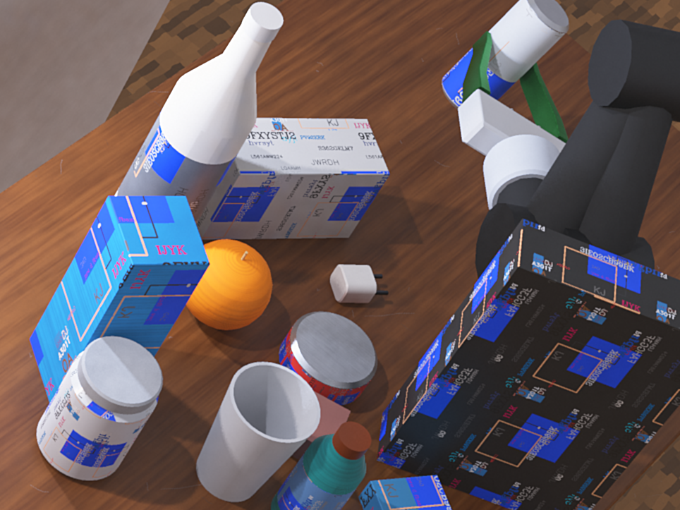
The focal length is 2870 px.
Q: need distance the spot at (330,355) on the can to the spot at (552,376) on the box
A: about 0.22 metres
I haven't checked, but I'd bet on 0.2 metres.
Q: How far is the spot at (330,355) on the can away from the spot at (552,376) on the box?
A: about 0.22 metres
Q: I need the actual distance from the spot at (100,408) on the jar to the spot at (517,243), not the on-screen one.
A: about 0.37 metres
